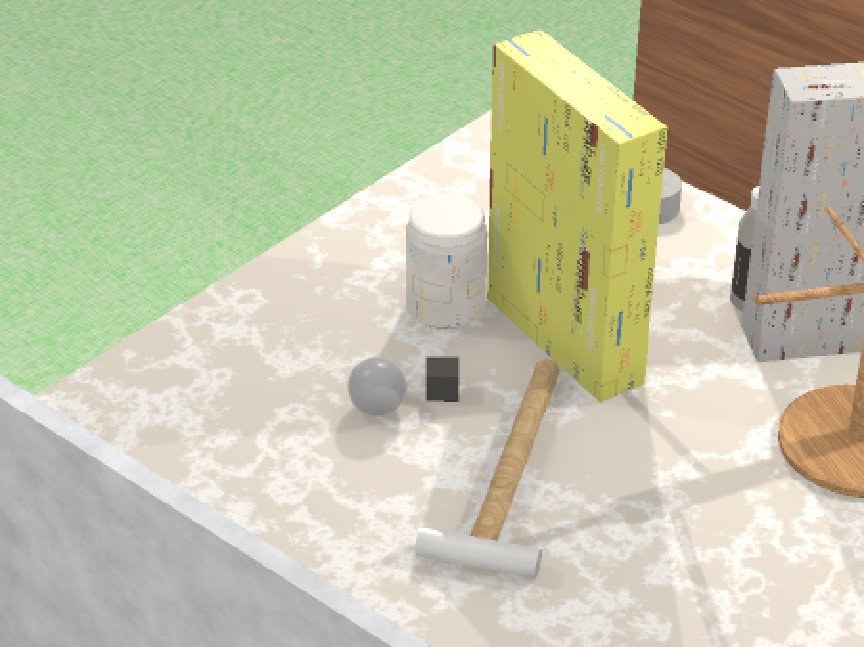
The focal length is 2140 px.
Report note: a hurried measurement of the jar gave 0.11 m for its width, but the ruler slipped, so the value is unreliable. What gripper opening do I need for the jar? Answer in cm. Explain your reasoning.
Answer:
Distance from the camera ≈ 211.7 cm
Endpoints: (407, 261), (485, 261)
Size in pixels = 485 - 407 = 78 px
Real size = distance from the camera · size in pixels / focal length = 211.7 · 78 / 2140 = 7.7 cm
